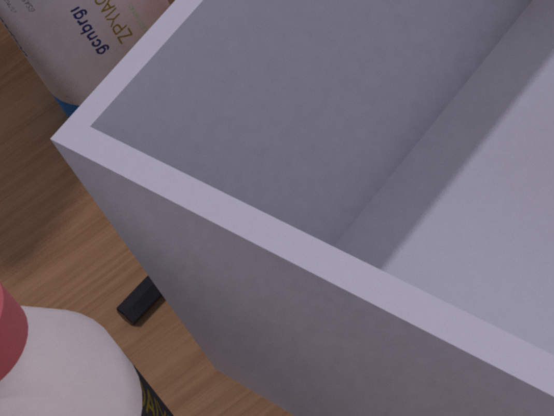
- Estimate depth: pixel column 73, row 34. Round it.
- 56 centimeters
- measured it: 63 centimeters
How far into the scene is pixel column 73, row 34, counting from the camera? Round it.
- 63 centimeters
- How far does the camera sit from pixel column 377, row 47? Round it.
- 57 centimeters
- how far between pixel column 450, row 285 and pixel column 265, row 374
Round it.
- 7 centimeters
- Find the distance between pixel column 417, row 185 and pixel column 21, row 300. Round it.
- 16 centimeters
